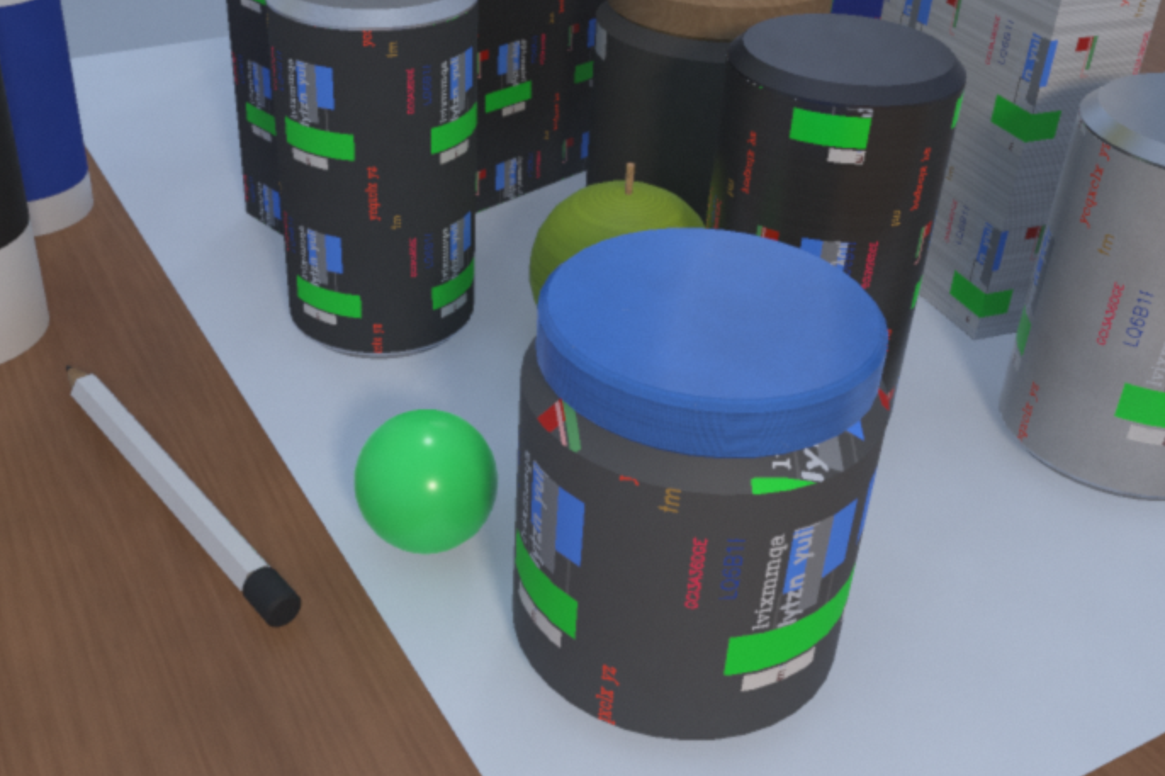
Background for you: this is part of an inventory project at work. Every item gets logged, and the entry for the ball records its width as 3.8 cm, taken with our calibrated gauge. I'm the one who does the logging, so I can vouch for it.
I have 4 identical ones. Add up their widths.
15.2 cm.
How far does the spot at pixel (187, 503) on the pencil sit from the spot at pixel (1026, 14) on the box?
29.9 cm.
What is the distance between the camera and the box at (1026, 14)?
41.4 cm.
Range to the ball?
34 cm.
